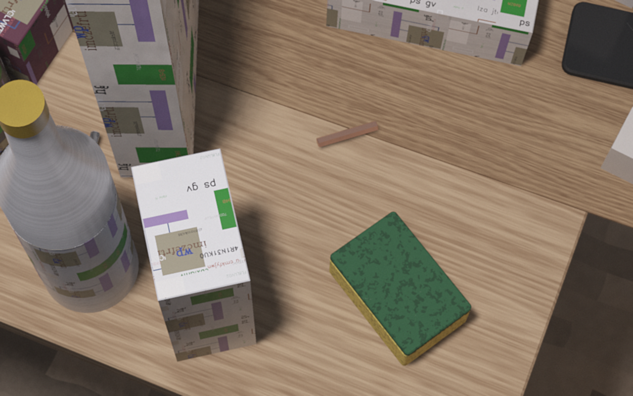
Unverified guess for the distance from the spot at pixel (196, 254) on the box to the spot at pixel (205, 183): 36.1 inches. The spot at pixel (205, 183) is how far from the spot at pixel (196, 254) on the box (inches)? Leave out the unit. 2
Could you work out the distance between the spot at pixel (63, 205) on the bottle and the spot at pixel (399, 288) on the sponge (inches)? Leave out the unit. 11.1
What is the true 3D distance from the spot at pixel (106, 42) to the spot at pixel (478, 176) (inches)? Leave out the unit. 14.1
